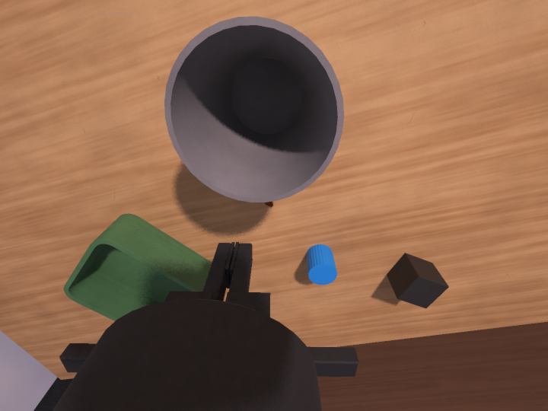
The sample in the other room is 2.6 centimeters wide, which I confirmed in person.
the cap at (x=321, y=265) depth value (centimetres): 26
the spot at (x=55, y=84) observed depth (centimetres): 21
